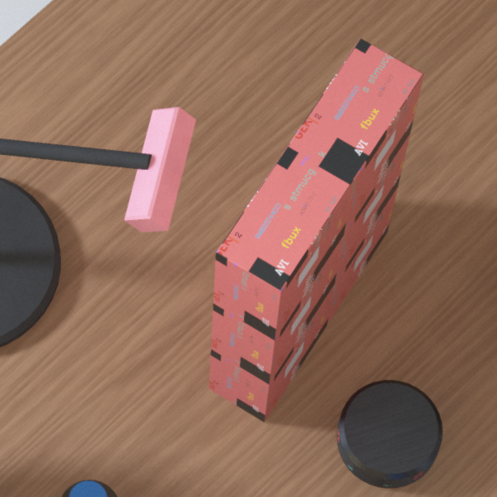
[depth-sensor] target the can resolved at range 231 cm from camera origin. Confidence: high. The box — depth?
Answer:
203 cm
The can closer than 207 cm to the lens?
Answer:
No
